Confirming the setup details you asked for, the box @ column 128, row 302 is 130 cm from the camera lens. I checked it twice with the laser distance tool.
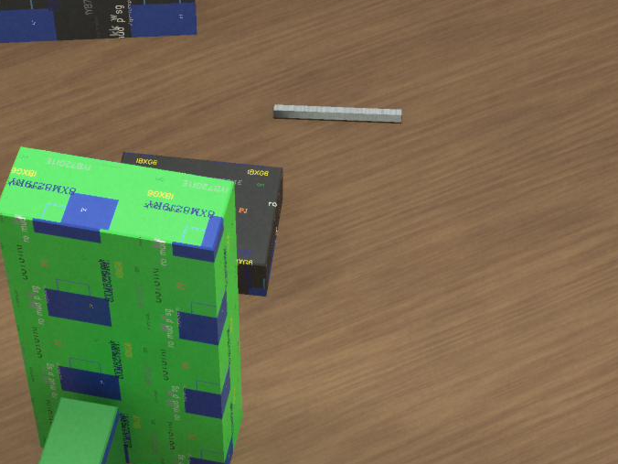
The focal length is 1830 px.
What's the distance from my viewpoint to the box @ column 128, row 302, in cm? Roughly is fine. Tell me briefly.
130 cm from the camera.
